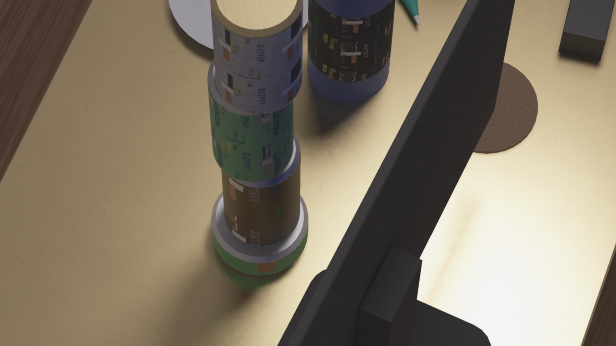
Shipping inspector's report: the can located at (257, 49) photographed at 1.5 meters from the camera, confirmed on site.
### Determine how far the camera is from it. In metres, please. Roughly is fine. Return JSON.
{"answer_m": 1.5}

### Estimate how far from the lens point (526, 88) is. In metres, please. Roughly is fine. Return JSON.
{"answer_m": 1.9}

